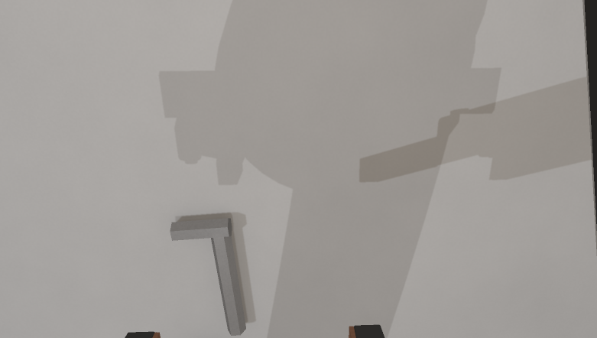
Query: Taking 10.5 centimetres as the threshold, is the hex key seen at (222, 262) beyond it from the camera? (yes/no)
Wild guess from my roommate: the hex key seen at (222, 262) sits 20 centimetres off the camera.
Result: Yes.
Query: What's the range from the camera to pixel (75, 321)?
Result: 16.6 centimetres.
